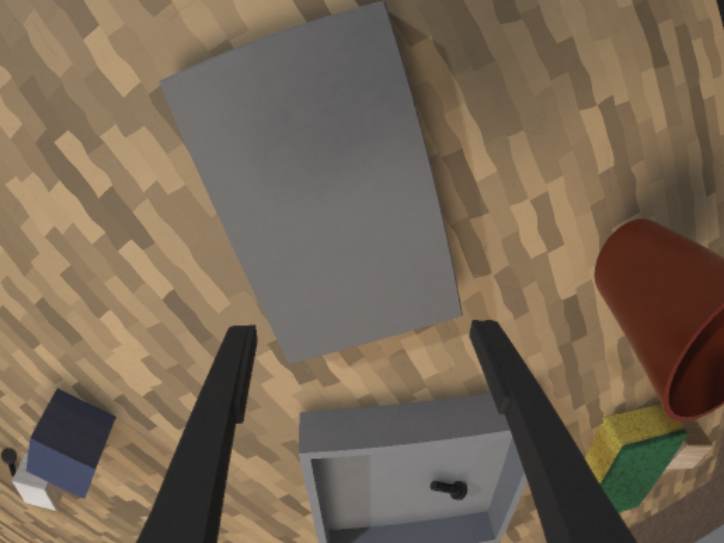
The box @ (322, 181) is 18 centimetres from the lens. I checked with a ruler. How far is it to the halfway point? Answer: 9 centimetres.
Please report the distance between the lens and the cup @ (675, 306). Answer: 16.6 centimetres.
